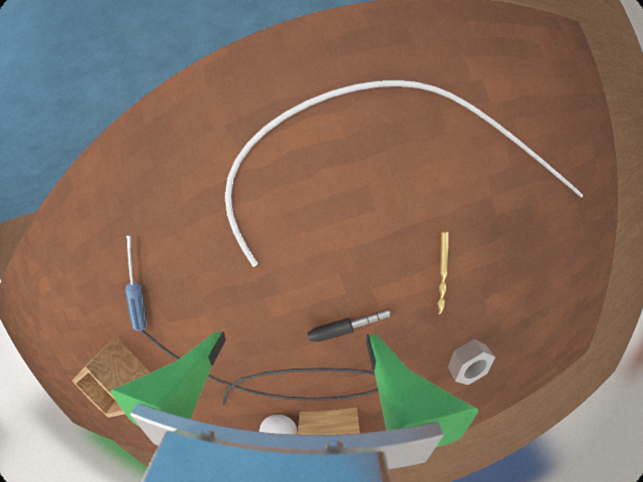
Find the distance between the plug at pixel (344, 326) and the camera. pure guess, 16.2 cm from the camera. Approximately 16.9 cm.
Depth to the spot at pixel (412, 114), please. Maybe 13.7 cm.
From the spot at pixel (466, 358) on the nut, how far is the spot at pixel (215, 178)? My estimate is 24.8 cm.
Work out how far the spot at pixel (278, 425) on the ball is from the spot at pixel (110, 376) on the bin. I get 18.5 cm.
